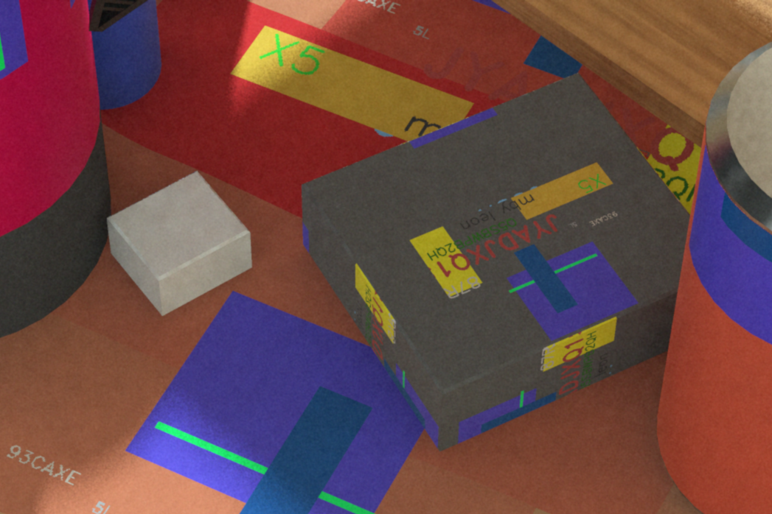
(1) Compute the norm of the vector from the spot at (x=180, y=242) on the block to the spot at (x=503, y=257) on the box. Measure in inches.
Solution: About 3.3 inches.
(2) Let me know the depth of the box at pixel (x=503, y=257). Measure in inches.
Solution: About 25.4 inches.
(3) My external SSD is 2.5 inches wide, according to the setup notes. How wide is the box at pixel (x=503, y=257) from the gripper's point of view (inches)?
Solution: About 3.5 inches.
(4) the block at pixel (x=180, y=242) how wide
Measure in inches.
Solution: About 1.3 inches.
